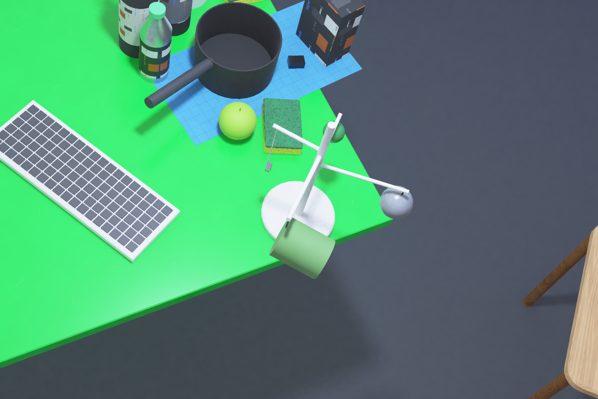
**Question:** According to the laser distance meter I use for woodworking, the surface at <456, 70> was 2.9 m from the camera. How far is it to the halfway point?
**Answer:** That comes to 1.45 m.

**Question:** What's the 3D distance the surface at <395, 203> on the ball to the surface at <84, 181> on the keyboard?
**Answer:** Straight line: 0.57 m.

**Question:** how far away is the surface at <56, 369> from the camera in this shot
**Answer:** The camera is 2.21 m from the surface at <56, 369>.

